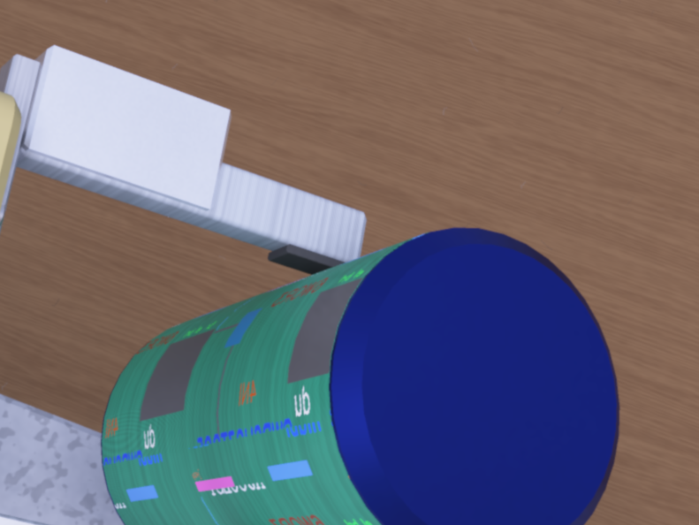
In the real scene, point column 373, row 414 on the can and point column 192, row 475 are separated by 7 cm, point to point.
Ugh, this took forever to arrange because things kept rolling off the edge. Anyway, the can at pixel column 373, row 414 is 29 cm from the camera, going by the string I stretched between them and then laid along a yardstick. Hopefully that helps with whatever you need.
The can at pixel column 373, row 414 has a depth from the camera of 29 cm.
